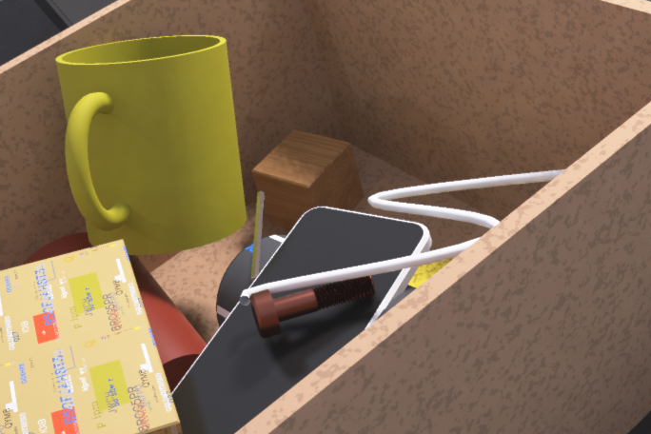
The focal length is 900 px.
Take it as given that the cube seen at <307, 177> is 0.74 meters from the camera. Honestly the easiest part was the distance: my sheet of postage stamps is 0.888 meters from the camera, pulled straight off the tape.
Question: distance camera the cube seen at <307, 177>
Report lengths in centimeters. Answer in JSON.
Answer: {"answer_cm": 74}

